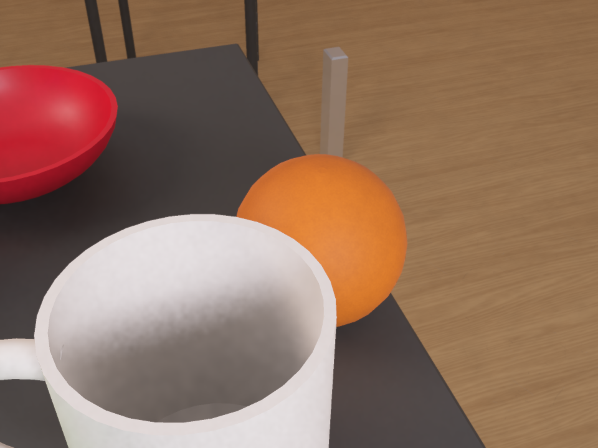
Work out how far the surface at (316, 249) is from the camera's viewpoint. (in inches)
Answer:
9.5in
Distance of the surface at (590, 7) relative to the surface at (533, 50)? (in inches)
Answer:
18.1in
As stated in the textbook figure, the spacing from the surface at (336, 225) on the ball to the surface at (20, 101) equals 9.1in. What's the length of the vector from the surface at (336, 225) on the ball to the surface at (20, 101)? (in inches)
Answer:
9.1in
